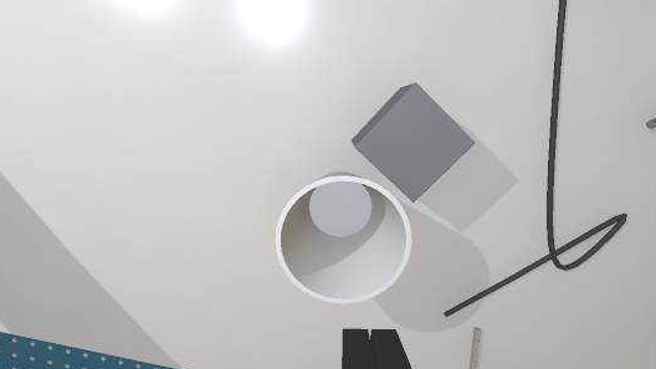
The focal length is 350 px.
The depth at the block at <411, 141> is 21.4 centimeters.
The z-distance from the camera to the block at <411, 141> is 21.4 centimeters.
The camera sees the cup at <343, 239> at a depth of 27.3 centimeters.
